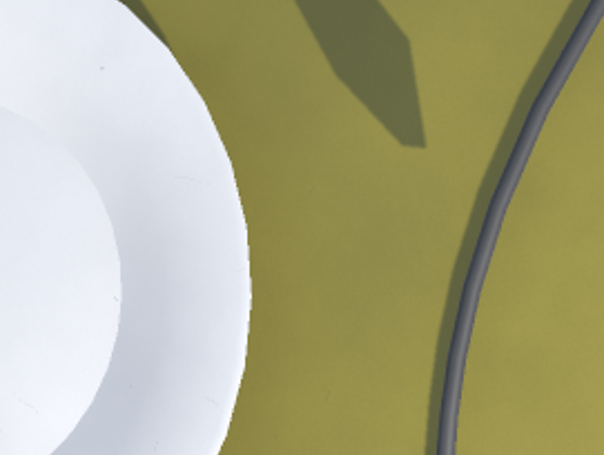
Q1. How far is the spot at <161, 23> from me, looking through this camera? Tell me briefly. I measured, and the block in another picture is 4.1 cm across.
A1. The spot at <161, 23> sits about 28.7 cm away.

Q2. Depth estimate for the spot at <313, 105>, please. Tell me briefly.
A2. About 27 cm from the camera.

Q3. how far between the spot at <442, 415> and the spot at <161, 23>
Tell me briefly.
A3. Somewhere around 14.9 cm.

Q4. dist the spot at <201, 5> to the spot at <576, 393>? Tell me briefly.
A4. The distance is about 16.5 cm.

